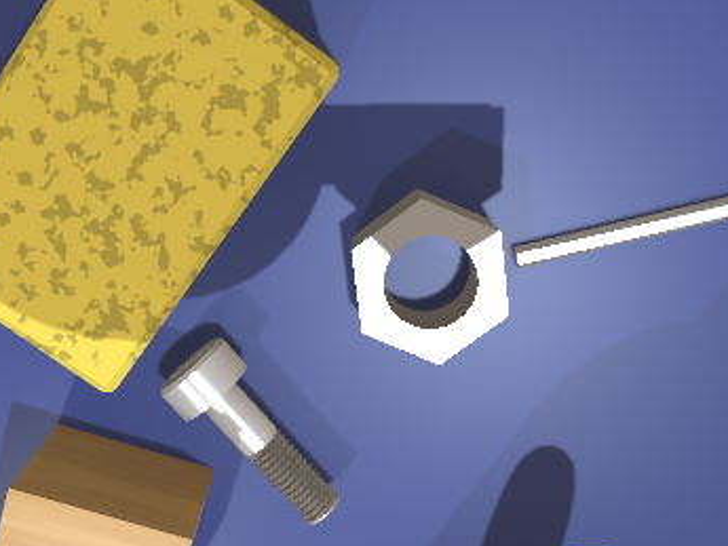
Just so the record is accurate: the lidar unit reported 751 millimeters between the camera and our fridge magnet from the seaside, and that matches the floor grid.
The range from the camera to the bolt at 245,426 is 247 millimeters.
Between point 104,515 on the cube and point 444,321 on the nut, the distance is 84 millimeters.
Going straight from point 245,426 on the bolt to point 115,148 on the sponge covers 69 millimeters.
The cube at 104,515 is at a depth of 224 millimeters.
